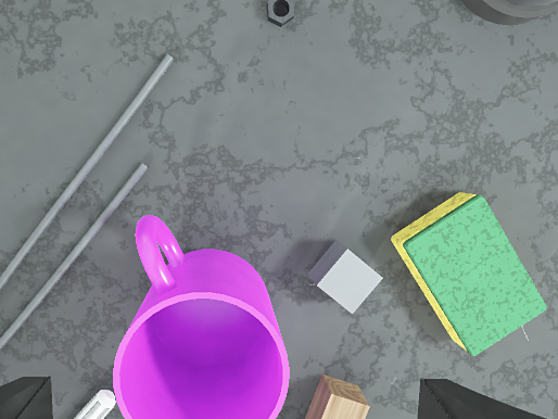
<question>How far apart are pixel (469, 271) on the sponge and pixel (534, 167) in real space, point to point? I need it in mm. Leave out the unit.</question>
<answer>91</answer>
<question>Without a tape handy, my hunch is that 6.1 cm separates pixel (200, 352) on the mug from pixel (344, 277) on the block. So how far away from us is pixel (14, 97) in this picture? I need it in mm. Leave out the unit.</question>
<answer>280</answer>
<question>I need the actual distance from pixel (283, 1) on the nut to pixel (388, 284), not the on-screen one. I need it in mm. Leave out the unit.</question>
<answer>199</answer>
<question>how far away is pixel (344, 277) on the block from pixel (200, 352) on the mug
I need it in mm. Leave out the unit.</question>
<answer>111</answer>
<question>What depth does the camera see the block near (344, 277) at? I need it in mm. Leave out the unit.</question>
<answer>288</answer>
